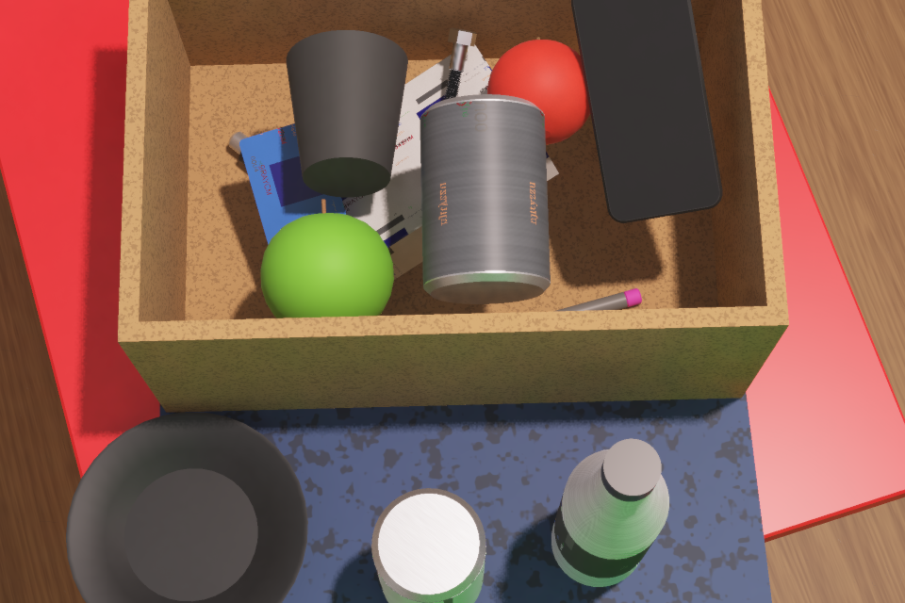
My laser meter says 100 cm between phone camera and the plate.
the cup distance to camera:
93 cm.
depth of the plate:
100 cm.
